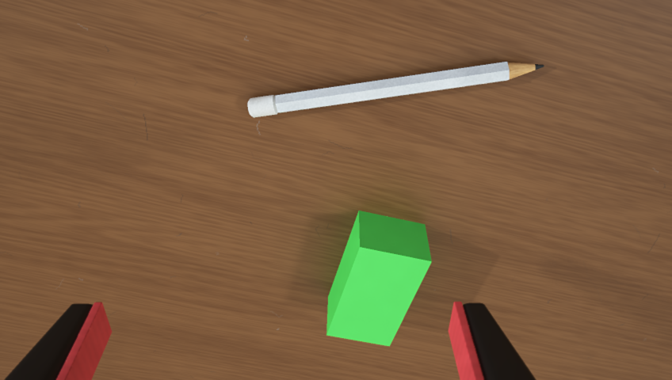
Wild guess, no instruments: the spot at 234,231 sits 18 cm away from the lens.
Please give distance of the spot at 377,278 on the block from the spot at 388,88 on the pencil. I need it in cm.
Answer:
8.6 centimetres
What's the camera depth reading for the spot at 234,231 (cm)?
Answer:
25.4 centimetres
